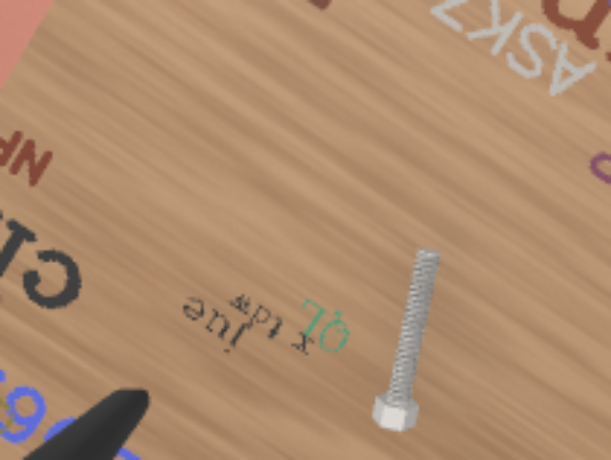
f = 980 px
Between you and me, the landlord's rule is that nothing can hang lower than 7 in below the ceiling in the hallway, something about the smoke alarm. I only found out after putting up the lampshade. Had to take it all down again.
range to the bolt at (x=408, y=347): 8 in
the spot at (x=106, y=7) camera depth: 8 in
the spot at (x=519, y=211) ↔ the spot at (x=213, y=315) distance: 3 in
